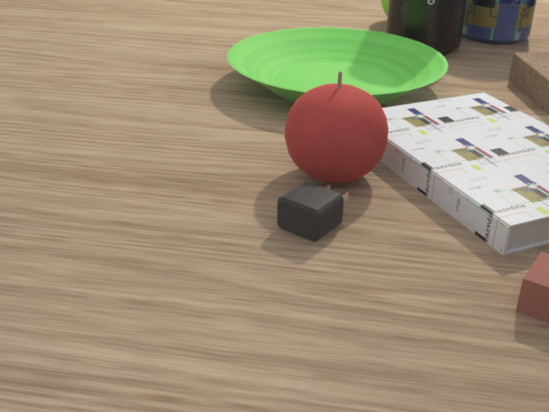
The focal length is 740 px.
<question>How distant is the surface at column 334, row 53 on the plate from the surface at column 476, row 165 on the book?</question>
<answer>It's about 264 mm.</answer>
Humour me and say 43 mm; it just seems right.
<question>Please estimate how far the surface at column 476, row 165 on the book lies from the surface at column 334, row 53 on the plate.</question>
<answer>264 mm or so.</answer>
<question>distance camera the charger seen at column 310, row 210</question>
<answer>Depth: 397 mm.</answer>
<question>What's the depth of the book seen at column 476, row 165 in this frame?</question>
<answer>The depth is 452 mm.</answer>
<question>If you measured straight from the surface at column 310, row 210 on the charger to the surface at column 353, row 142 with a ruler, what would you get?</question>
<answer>About 60 mm.</answer>
